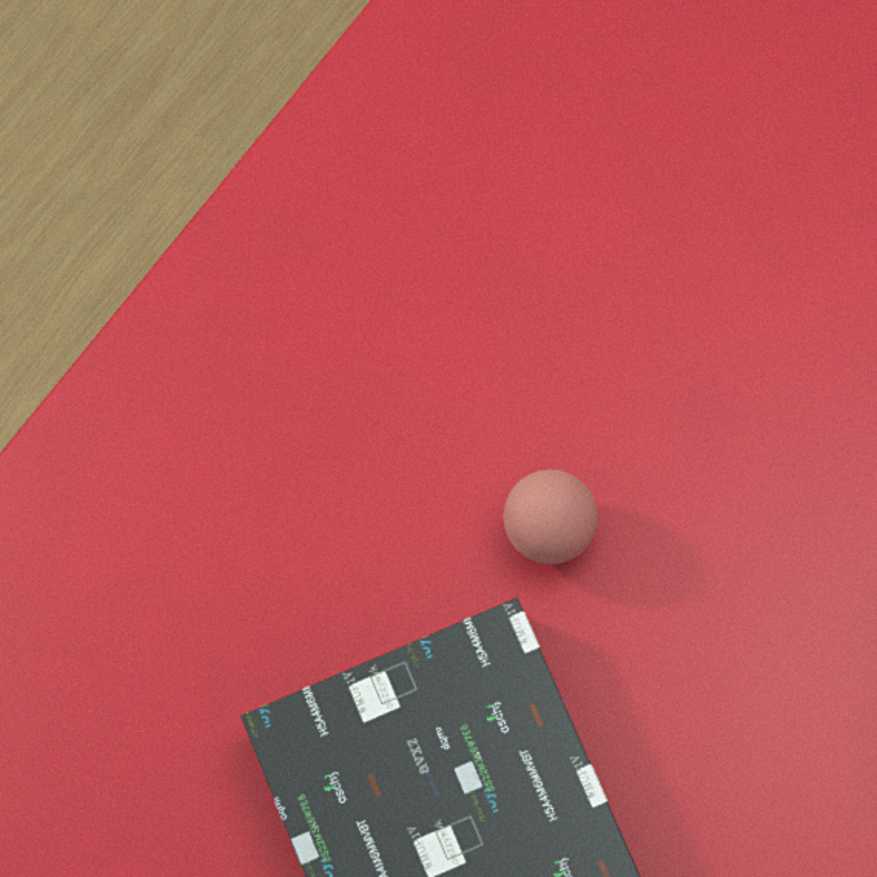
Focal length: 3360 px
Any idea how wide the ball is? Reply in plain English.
It measures about 0.04 m.
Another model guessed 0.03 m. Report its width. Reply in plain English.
I'd estimate 0.04 m.
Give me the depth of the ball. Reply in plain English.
That's 1.51 m.
